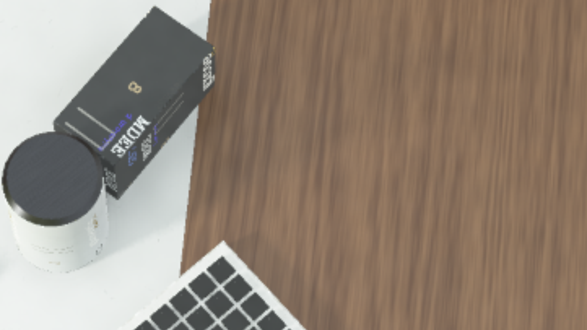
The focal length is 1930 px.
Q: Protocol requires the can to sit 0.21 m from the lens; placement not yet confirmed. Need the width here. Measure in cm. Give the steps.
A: Depth ~ 139.7 cm
Edge pixels: (9, 212), (104, 191)
Span in pixels = sqrt((104 - 9)**2 + (212 - 191)**2) = 97 px
Real span = depth * span in pixels / focal length = 139.7 * 97 / 1930 = 7.0 cm
